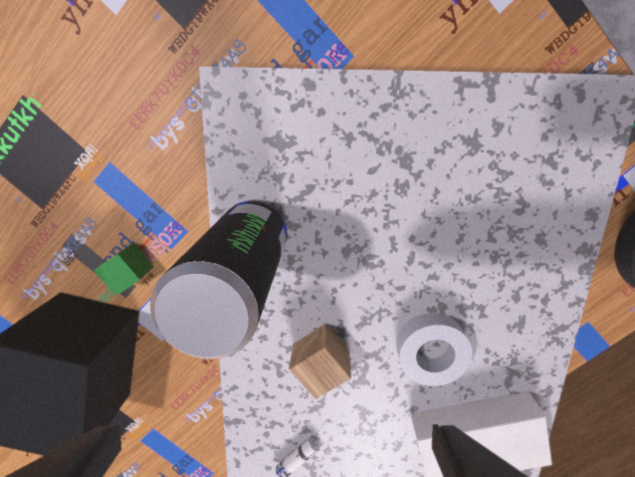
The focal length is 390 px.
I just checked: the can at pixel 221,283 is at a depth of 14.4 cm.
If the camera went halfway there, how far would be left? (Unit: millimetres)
72 mm

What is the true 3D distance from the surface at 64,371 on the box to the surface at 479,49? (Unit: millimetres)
About 290 mm

